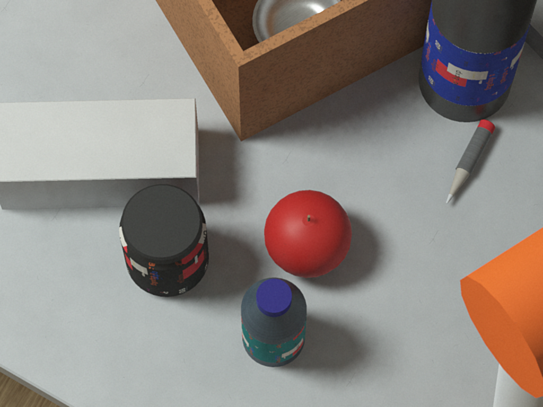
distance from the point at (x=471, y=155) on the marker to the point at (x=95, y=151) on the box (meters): 0.35
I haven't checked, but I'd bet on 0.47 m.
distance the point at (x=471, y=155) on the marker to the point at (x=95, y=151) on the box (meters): 0.35
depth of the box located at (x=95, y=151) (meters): 1.7
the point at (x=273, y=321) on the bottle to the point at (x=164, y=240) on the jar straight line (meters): 0.12
